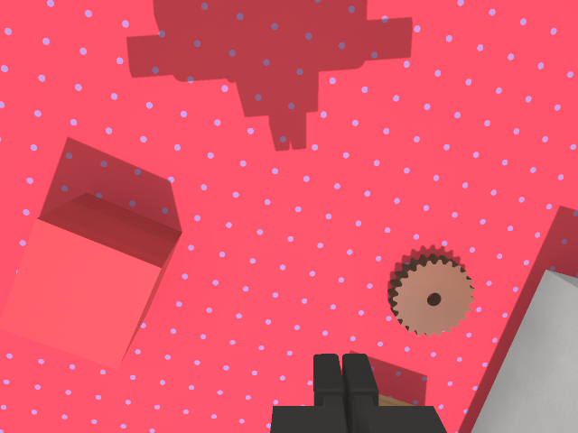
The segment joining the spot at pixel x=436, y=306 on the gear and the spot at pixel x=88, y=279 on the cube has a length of 17 centimetres.
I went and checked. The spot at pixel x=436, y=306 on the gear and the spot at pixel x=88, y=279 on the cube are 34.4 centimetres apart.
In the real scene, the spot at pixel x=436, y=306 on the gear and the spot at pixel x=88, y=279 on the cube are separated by 34.4 centimetres, point to point.
